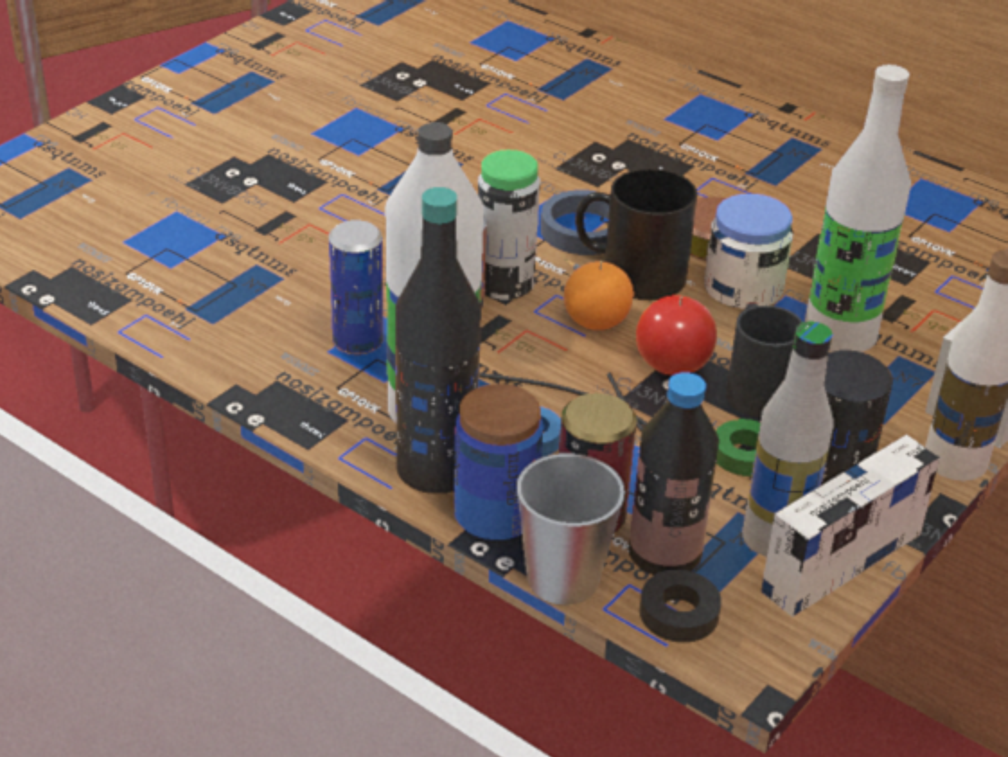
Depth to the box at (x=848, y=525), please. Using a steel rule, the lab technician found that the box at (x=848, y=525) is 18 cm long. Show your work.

Physical size = 18.0 cm (your figure)
Endpoints: (763, 578), (937, 466)
Size in pixels = √((937 − 763)² + (578 − 466)²) = 207 px
Focal length ≈ 1720 px
Depth = focal length × physical size / size in pixels = 1720 × 18.0 / 207 = 149.6 cm
